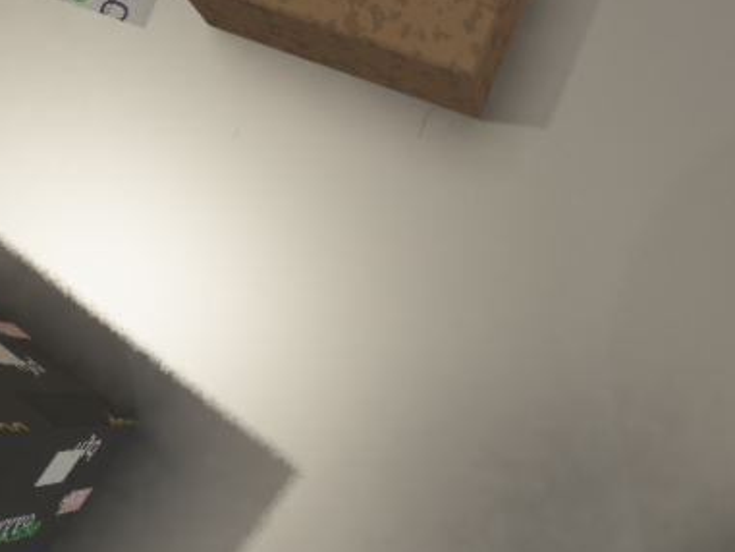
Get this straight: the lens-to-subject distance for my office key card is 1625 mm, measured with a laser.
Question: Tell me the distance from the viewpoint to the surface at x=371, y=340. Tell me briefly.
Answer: Somewhere near 201 mm.

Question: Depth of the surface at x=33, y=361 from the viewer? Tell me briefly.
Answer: The depth is 197 mm.

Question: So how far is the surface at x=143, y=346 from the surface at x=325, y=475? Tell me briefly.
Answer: Roughly 51 mm.

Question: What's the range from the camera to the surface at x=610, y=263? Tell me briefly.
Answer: I'd say 196 mm.

